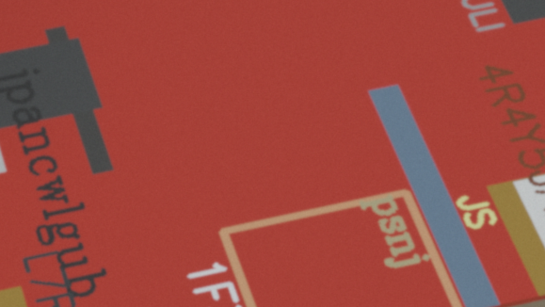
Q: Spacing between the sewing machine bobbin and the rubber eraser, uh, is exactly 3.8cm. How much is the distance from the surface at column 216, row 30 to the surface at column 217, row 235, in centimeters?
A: 4.4cm
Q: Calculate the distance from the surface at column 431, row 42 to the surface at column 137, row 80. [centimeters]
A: 4.6cm
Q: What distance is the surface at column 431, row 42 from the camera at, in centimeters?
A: 42.4cm
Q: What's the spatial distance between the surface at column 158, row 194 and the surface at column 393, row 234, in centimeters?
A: 3.6cm
